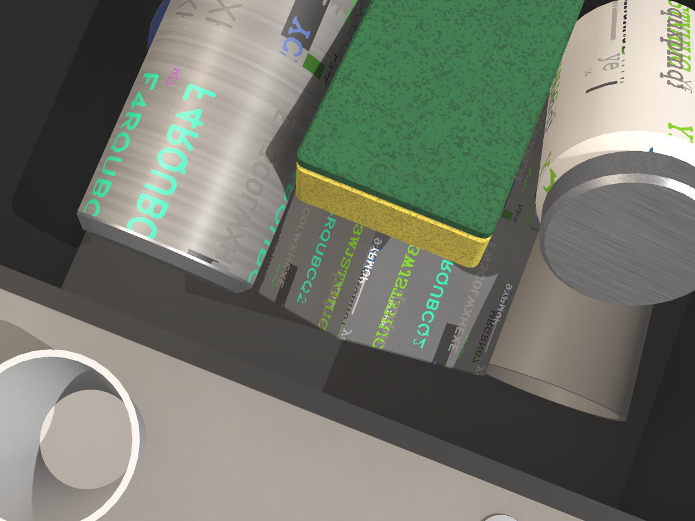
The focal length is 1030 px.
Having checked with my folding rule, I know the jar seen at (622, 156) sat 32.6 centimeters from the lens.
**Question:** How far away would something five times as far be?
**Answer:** 163 centimeters.

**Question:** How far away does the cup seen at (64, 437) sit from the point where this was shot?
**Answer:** Around 49 centimeters.

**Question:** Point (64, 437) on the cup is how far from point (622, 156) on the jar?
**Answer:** Around 30 centimeters.

